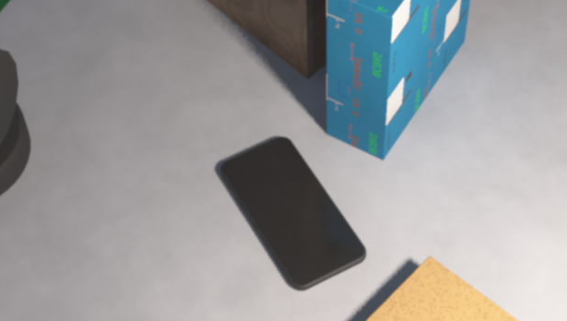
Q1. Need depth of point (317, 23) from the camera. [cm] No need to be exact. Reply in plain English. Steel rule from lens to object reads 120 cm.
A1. Along the camera's viewing axis, point (317, 23) is 120 cm out.

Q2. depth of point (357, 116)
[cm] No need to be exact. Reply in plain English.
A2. The distance from the camera to point (357, 116) is 108 cm.

